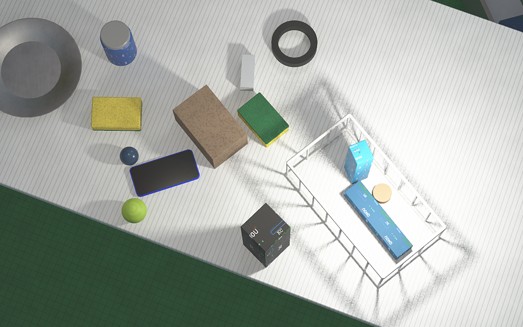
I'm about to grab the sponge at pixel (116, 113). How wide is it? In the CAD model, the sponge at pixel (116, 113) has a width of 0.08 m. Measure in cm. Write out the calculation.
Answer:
Actual size: about 8.0 cm (as stated)
There's nothing to calculate: the width is 8.0 cm.
